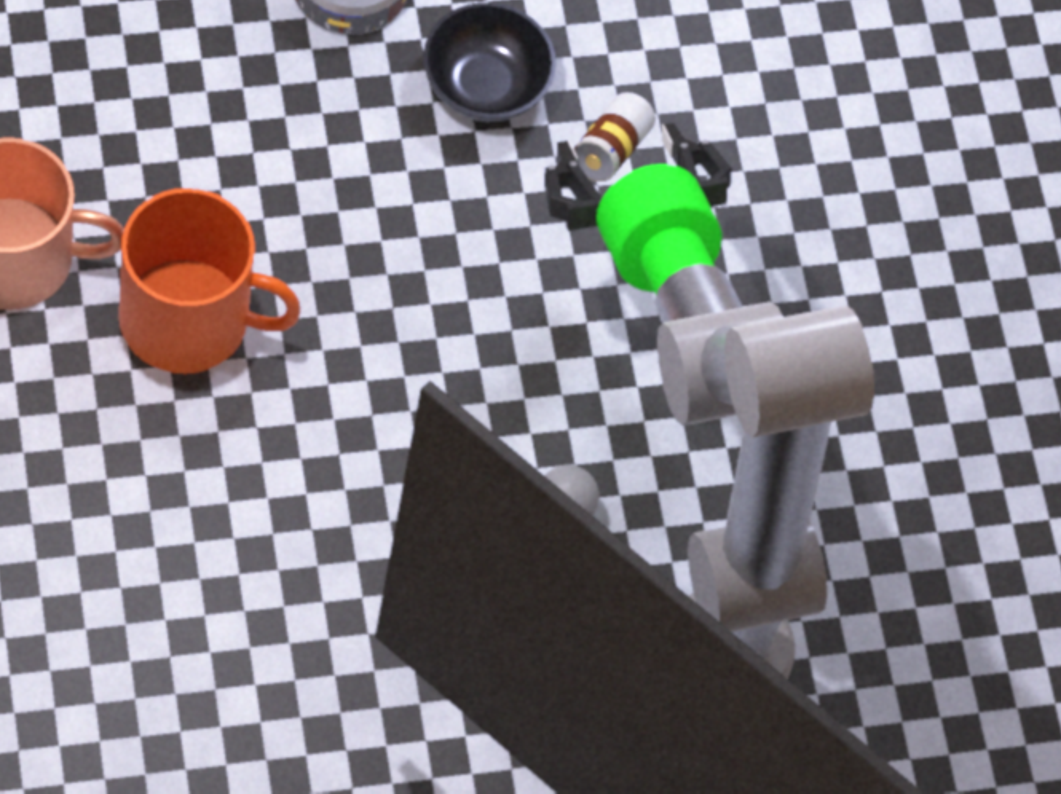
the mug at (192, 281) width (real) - 0.1 metres
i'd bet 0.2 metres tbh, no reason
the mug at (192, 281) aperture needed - 0.1 metres
